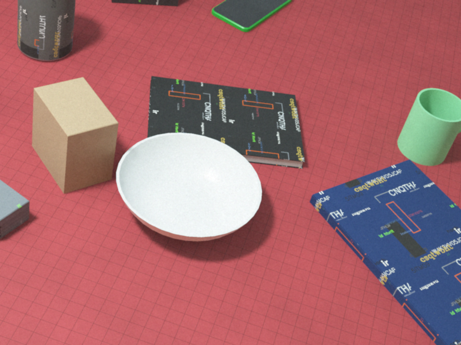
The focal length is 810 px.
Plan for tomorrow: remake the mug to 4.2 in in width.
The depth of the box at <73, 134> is 34.6 in.
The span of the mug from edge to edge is 2.7 in.
